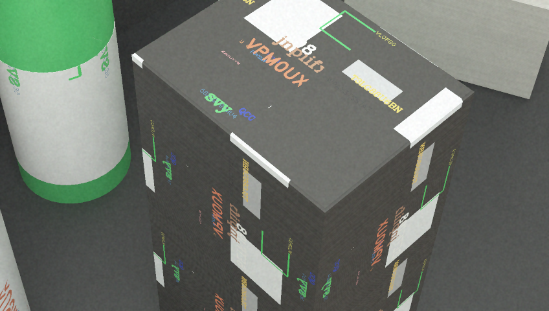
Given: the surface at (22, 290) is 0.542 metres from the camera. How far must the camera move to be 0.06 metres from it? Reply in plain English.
That would be 0.482 metres.
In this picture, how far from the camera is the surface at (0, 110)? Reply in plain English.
The scene depth at the surface at (0, 110) is 0.683 metres.
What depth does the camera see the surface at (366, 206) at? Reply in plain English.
The camera is separated from the surface at (366, 206) by 0.398 metres.
